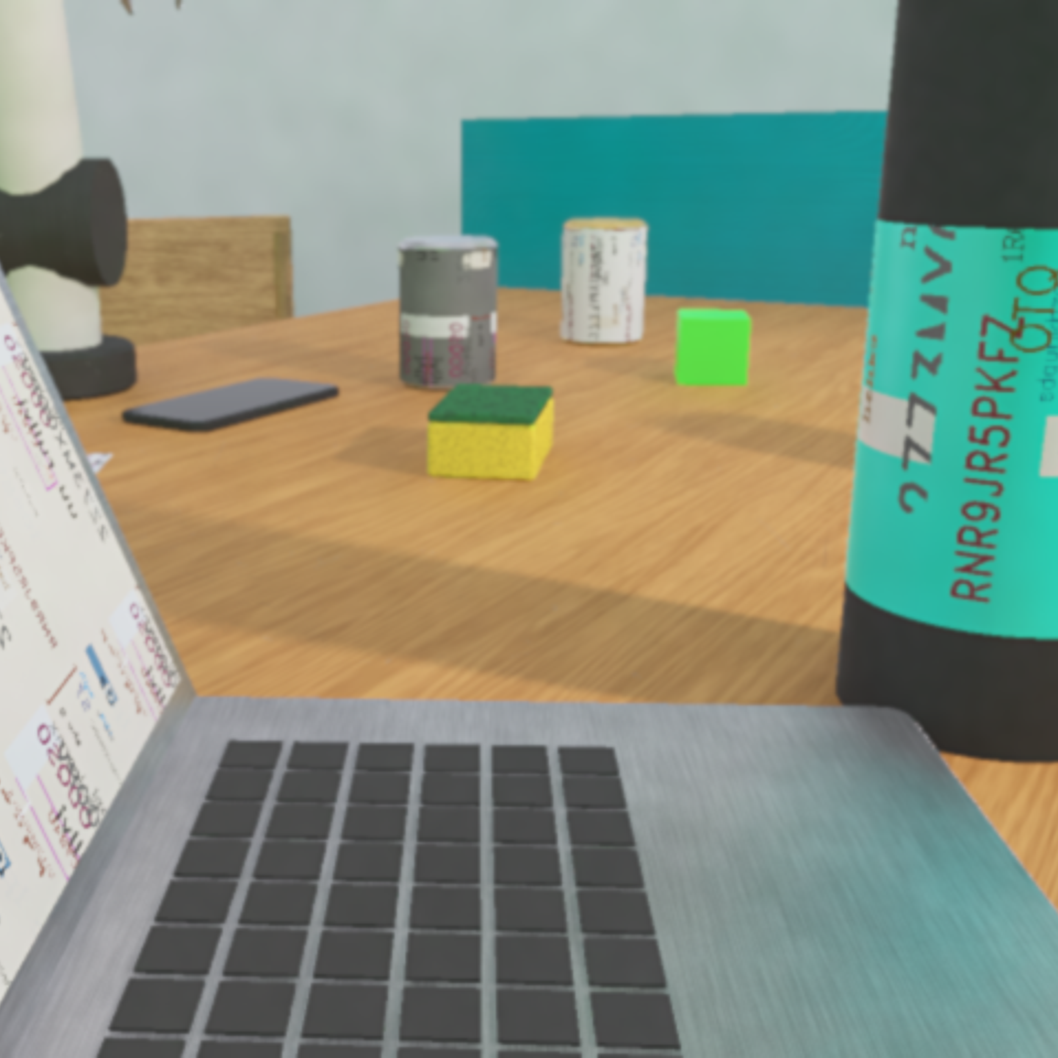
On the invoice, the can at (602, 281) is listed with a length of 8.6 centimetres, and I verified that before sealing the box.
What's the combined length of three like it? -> 25.8 centimetres.
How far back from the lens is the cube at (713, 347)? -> About 77.4 centimetres.
